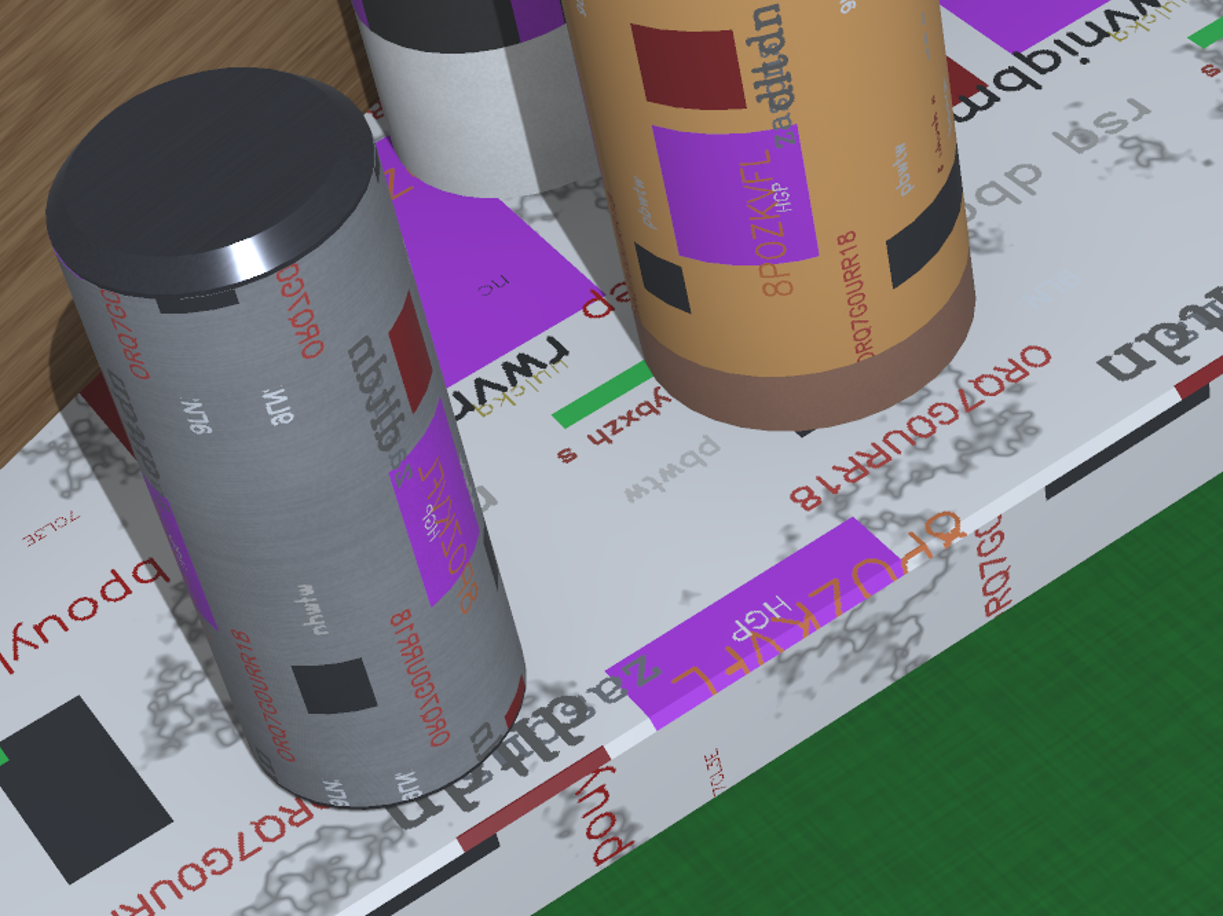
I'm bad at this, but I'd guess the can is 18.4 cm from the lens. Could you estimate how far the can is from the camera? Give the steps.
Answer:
Actual size ≈ 5.1 cm
Edges: (151, 495), (443, 382)
Size in pixels = √((443 − 151)² + (495 − 382)²) = 313 px
Focal length ≈ 3170 px
Depth = focal length × actual size / size in pixels = 3170 × 5.1 / 313 = 51.7 cm
